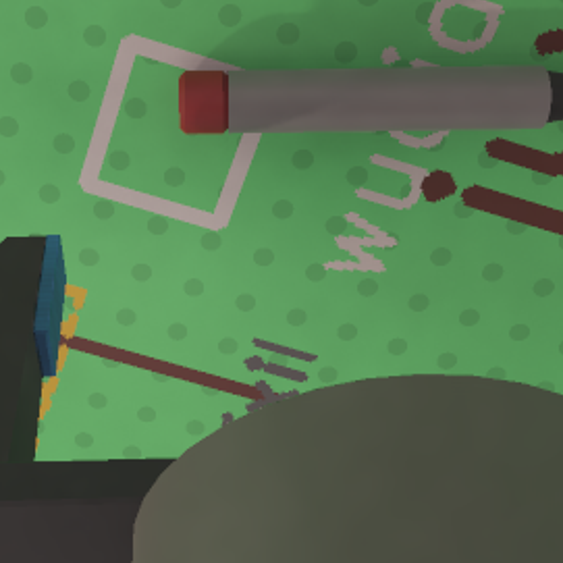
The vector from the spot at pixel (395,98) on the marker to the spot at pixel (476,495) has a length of 87 mm.
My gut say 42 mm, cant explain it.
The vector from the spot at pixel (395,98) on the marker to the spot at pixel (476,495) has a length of 87 mm.
